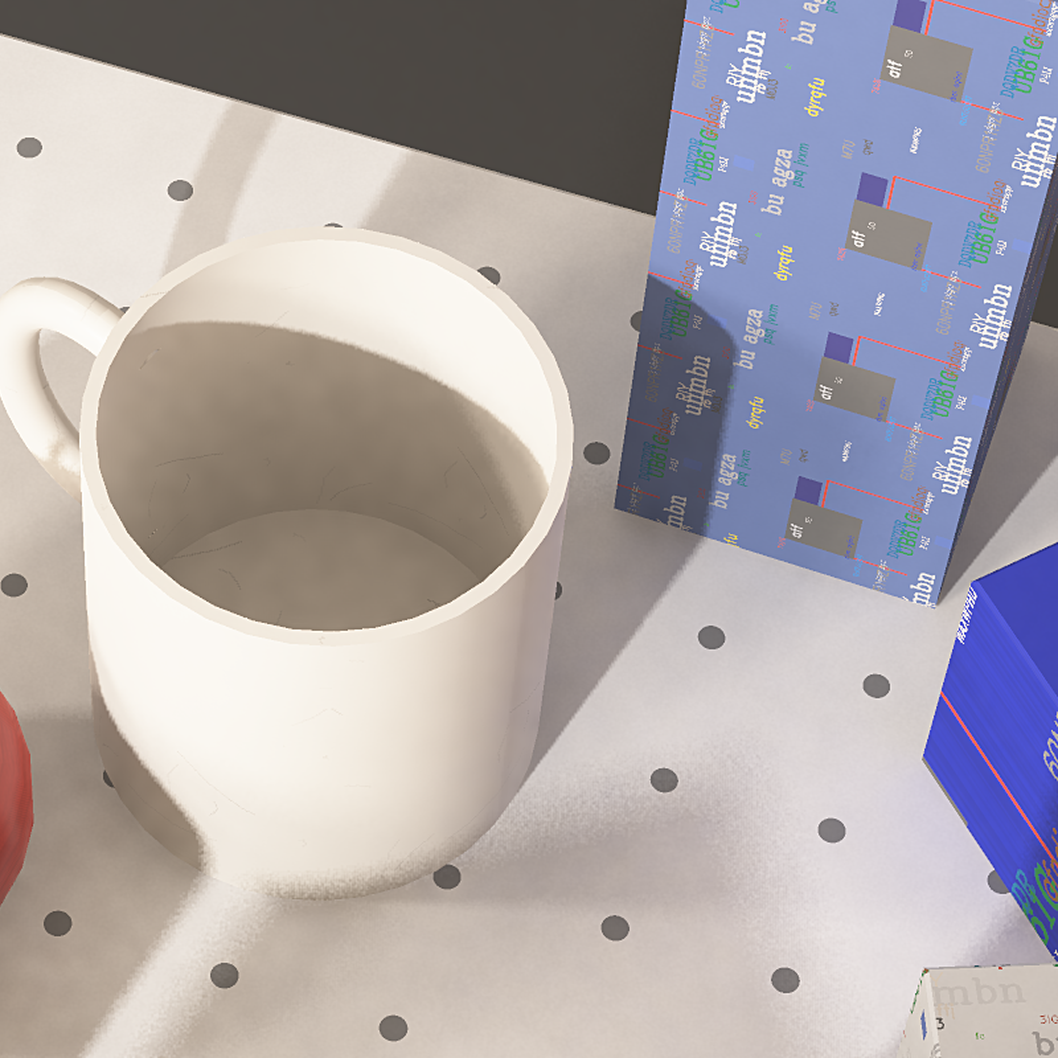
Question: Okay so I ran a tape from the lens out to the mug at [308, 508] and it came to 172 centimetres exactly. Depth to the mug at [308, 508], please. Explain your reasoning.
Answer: Distance ≈ 172.0 cm (your figure)
No estimate is needed, so the answer is 172.0 cm.
